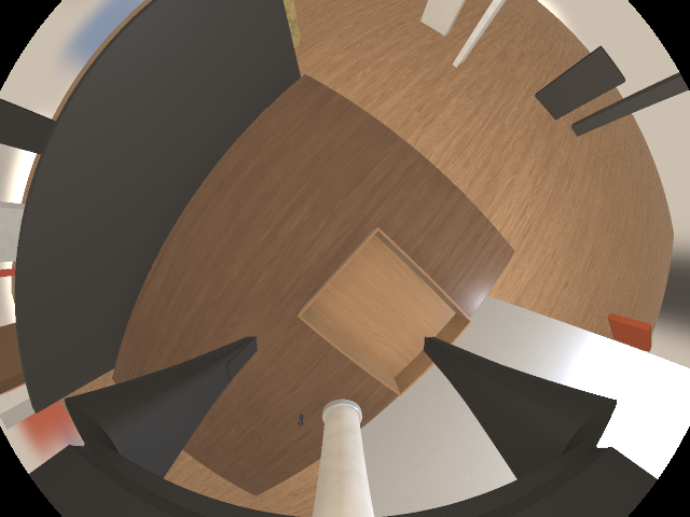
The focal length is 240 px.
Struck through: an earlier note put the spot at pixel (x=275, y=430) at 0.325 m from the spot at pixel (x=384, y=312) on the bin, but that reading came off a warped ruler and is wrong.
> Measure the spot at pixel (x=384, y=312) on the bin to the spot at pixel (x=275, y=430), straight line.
0.41 m
